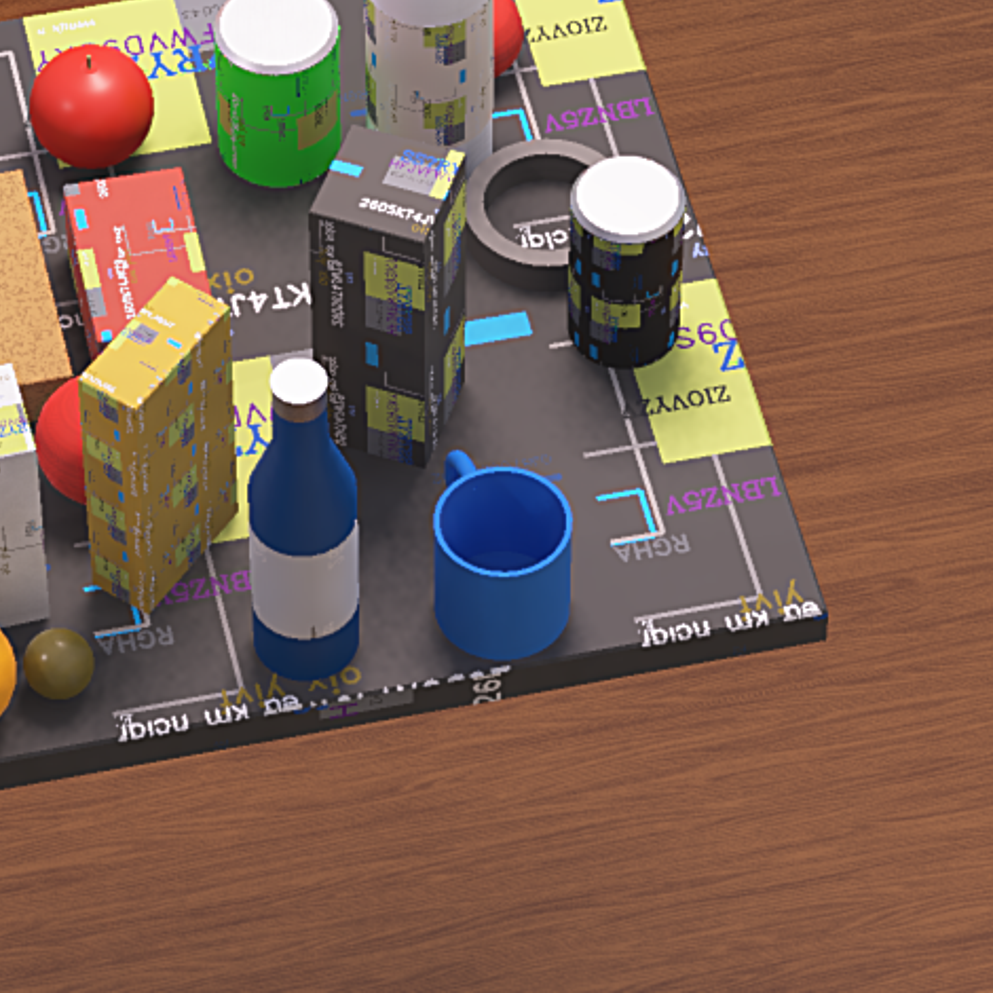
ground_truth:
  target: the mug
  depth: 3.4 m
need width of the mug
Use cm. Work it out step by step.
Distance ≈ 340.0 cm, as given
Edge pixels: (435, 554), (570, 558)
Apparent size = √((570 − 435)² + (558 − 554)²) = 135 px
Focal length ≈ 5920 px
True size = distance × apparent size / focal length = 340.0 × 135 / 5920 = 7.8 cm
